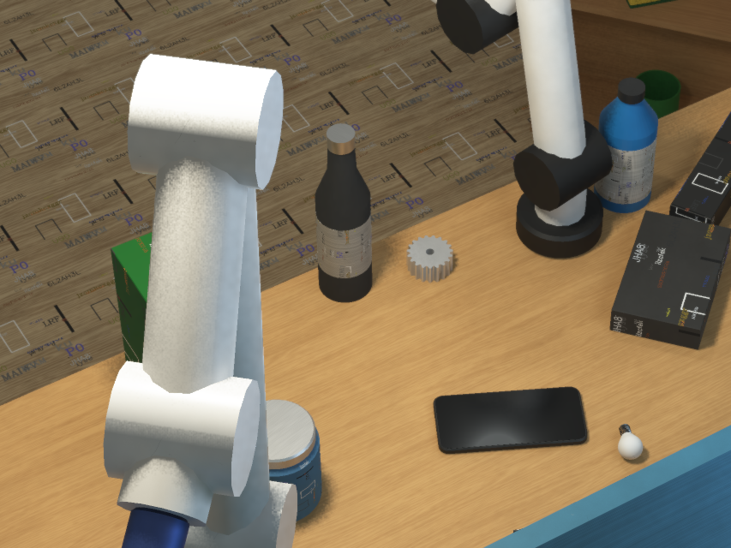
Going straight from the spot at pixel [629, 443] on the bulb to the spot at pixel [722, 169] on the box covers 0.41 m.
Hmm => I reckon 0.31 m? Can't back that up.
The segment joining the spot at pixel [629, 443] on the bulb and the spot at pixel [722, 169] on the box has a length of 0.41 m.
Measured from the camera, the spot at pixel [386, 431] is 2.51 m away.
